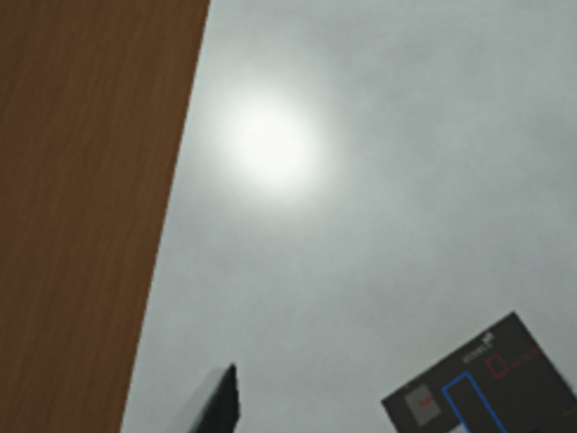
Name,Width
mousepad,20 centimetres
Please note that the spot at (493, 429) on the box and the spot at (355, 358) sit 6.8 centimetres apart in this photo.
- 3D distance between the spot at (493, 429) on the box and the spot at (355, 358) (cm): 6.8
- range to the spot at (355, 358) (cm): 23.7
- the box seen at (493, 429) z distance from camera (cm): 18.3
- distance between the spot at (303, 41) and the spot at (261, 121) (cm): 5.5
